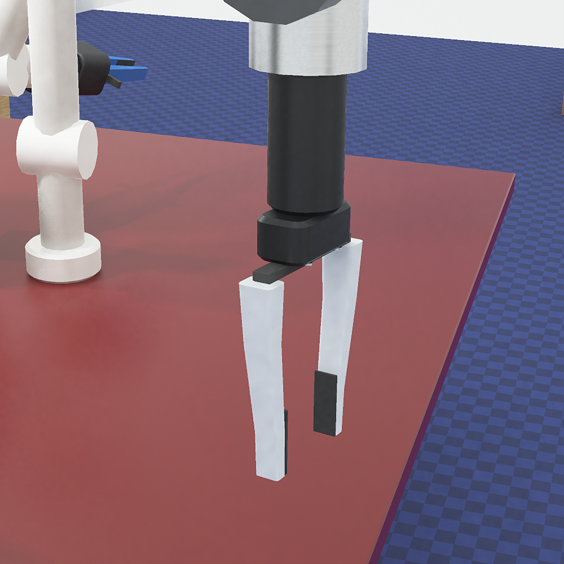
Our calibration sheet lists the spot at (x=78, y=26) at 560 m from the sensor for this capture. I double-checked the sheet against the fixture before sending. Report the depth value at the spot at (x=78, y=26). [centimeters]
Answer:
560 m can't be right. It looks like about 562 cm.
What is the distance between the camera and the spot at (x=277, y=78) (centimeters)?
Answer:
About 63.6 cm
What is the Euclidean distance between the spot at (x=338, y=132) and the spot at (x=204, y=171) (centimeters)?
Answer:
About 111.2 cm
